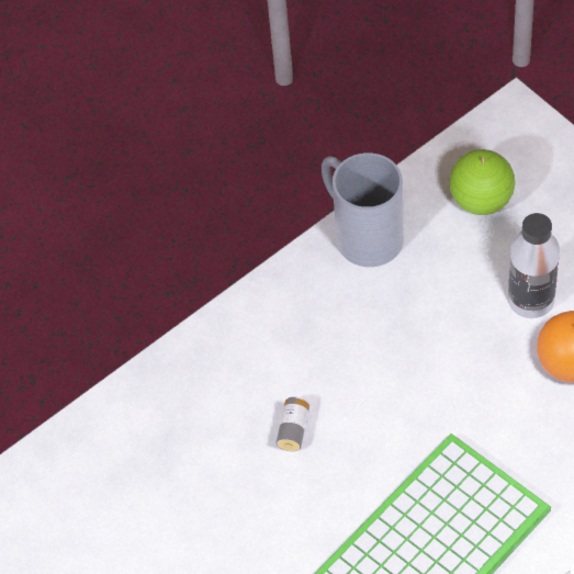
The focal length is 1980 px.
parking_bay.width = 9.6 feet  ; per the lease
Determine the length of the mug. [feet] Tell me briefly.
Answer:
The true length of the mug, not its pixel size, is 0.4 feet.
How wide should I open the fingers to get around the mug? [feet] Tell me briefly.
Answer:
The physical width of the mug comes out to 0.2 feet.
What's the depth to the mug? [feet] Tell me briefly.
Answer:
Relative to the camera, the mug sits at a depth of 6.7 feet.
